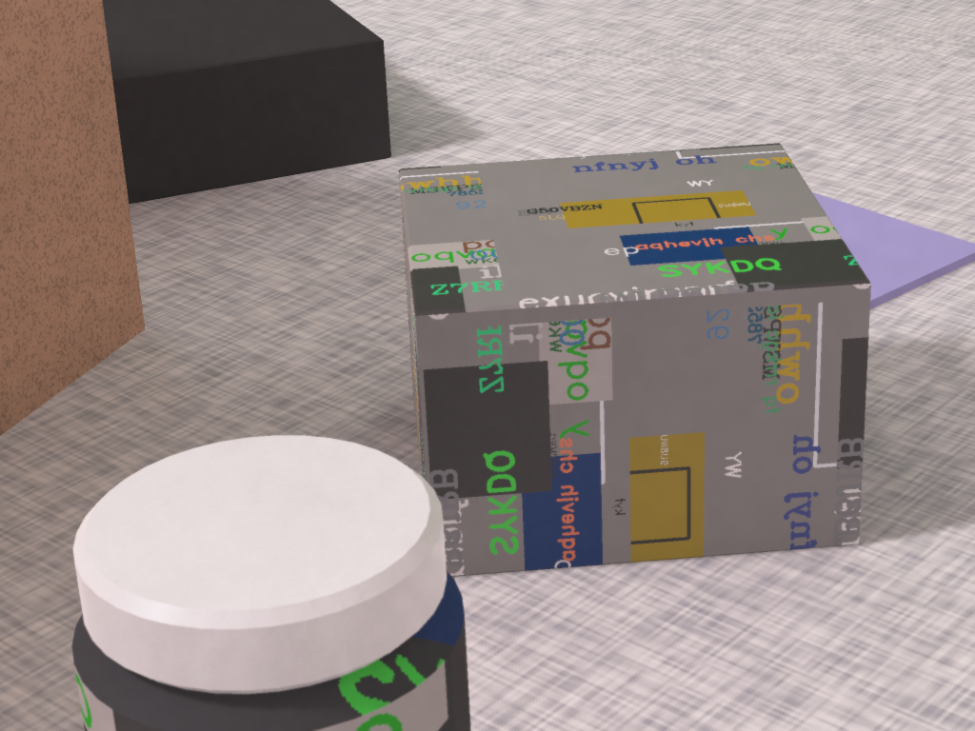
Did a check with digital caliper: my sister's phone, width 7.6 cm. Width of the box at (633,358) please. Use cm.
Roughly 11.1 cm
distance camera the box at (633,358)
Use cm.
Roughly 47.3 cm
